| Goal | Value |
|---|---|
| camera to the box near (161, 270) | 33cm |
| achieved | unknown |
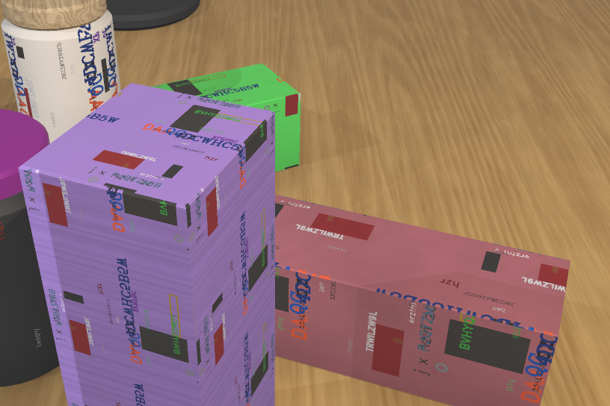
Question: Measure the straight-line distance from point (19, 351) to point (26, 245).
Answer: Roughly 6.8cm in a straight line.

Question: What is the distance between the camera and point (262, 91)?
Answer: Depth: 62.8cm.

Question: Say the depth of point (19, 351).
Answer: The depth is 43.9cm.

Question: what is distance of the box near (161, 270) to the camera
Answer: Looks like 27.9cm.

